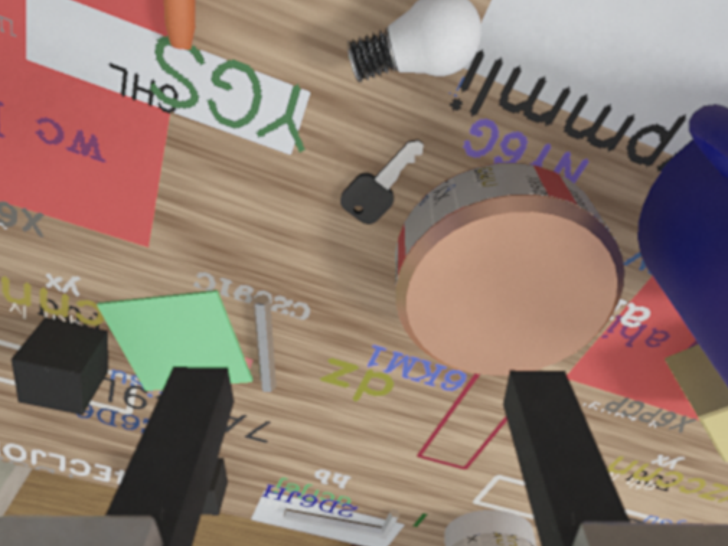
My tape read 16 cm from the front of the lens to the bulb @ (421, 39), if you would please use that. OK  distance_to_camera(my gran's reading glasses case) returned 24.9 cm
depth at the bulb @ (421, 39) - 16 cm
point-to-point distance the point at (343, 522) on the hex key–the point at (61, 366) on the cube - 20.4 cm
